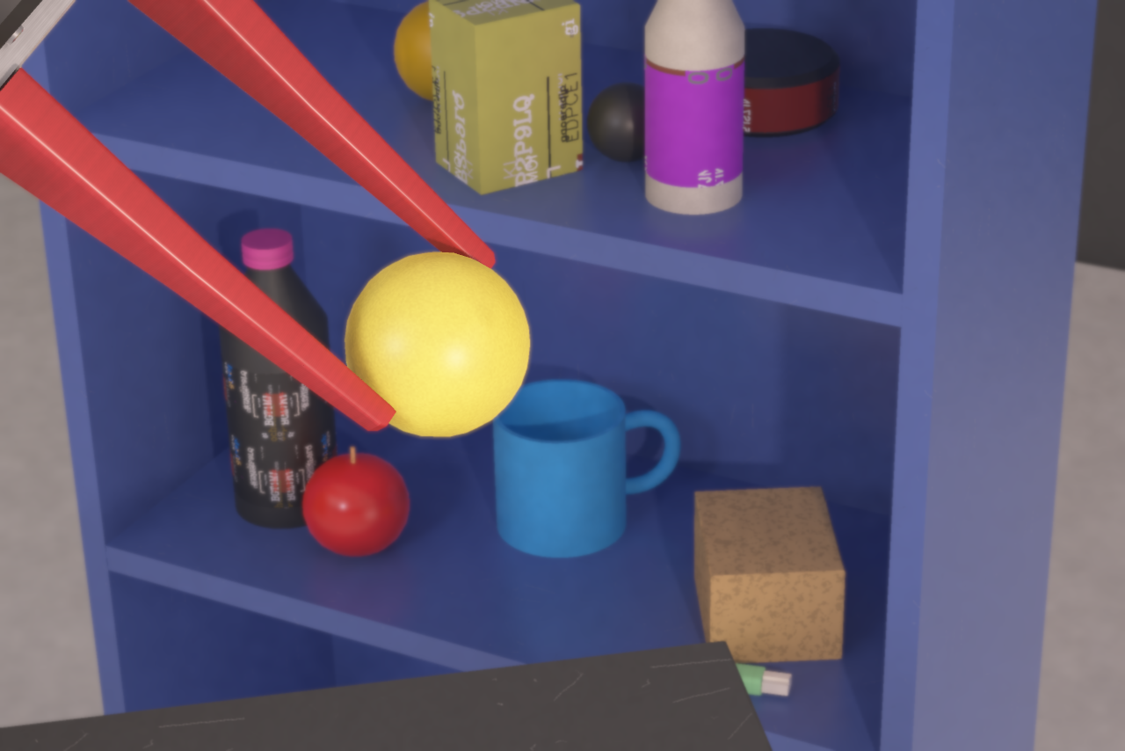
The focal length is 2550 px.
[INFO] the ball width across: 39 mm
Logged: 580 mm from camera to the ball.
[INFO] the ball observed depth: 580 mm
